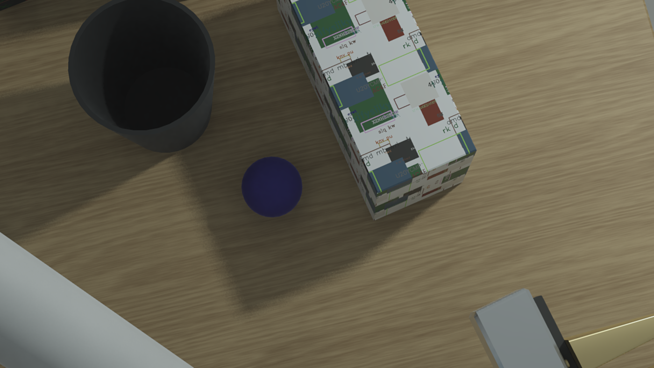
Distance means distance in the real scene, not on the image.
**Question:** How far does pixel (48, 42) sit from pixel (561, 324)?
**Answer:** 395 mm.

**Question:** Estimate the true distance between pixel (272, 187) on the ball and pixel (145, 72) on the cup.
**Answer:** 128 mm.

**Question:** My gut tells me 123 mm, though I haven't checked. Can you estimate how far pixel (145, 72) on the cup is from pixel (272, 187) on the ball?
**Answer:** 128 mm.

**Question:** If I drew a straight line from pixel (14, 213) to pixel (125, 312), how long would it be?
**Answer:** 101 mm.

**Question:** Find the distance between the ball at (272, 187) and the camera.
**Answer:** 826 mm.

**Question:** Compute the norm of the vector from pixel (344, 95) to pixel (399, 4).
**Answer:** 66 mm.

